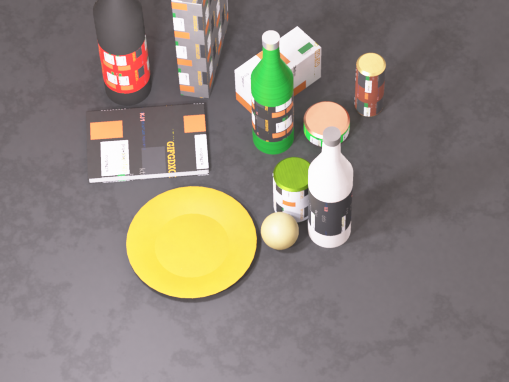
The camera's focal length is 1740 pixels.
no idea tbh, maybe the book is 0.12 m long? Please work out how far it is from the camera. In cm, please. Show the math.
Physical size ≈ 21.9 cm
Edge pixels: (87, 147), (205, 139)
Apparent size = √((205 − 87)² + (147 − 139)²) = 118 px
Distance = focal length × physical size ÷ apparent size = 1740 × 21.9 ÷ 118 = 322.9 cm
